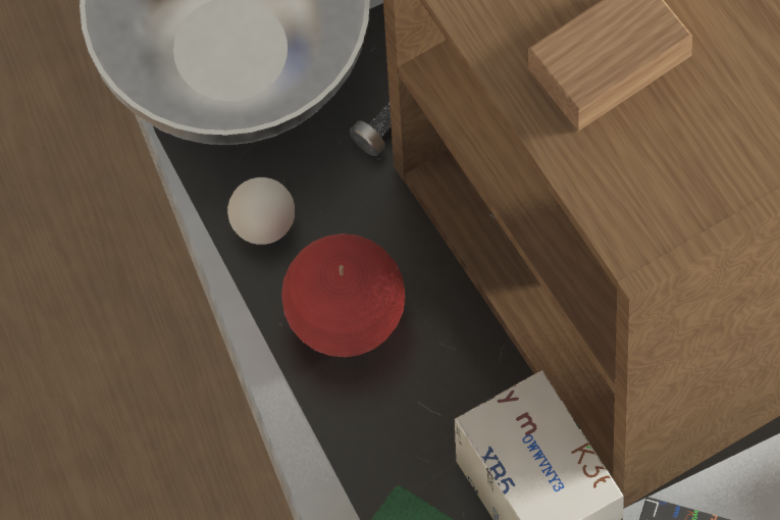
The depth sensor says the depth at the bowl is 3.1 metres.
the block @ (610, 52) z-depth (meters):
2.77
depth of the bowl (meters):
3.1
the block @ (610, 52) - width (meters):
0.04
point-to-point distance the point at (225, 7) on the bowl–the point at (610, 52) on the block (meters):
0.38
